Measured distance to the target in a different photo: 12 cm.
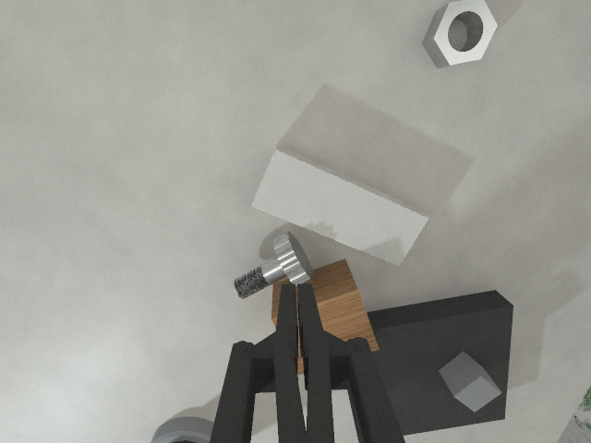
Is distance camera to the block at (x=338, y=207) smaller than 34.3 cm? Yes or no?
yes

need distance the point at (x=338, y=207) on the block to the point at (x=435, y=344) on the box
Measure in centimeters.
~17.2 cm

